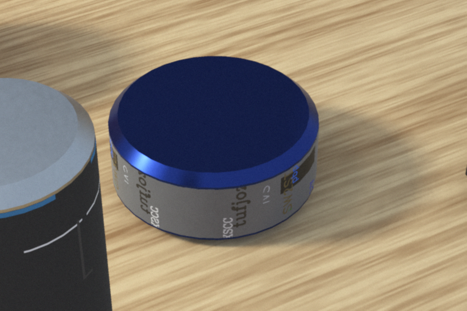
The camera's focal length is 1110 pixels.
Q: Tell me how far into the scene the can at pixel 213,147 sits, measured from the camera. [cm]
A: about 42.9 cm
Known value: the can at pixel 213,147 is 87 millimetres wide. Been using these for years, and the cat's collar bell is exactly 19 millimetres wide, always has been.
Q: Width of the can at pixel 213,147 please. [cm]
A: 8.7 cm
